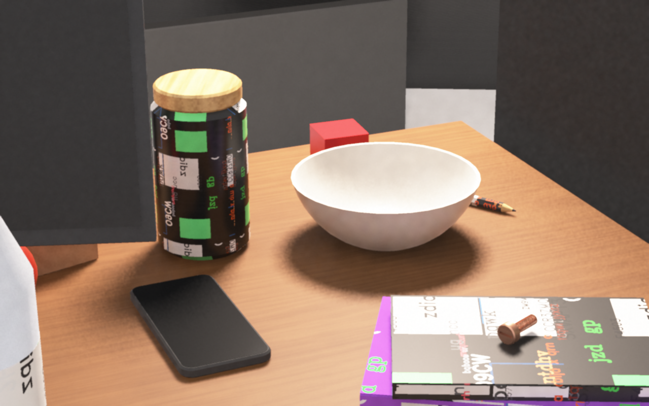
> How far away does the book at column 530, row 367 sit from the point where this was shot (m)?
0.925
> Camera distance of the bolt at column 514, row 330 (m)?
0.947
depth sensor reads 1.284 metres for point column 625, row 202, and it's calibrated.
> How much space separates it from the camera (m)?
1.284
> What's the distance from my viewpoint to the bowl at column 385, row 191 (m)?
1.244
